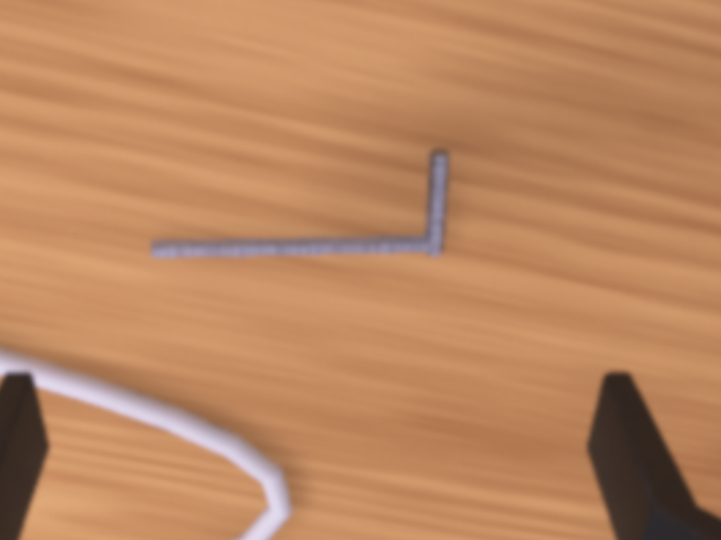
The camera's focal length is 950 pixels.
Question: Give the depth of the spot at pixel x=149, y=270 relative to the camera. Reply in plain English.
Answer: Along the camera's viewing axis, the spot at pixel x=149, y=270 is 0.192m out.

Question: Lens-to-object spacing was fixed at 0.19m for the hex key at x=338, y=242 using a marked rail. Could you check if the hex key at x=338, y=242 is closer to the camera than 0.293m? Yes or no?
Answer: Yes.

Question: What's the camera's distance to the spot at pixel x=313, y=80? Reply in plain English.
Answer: Seen from the camera, the spot at pixel x=313, y=80 lies at a depth of 0.176m.

